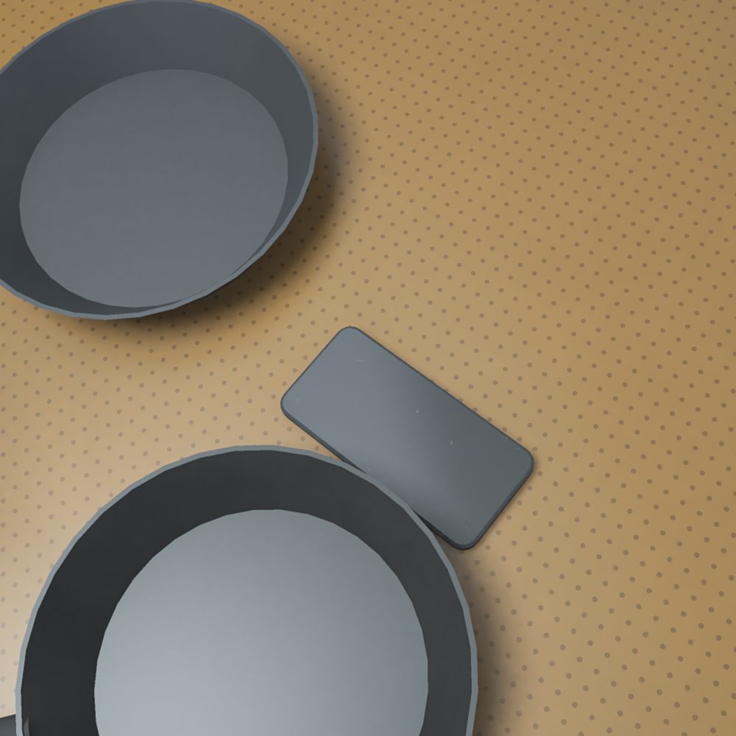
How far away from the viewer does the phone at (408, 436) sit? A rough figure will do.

58 cm

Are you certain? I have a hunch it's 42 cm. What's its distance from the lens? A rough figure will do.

58 cm

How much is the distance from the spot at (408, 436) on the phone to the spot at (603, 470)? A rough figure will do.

11 cm

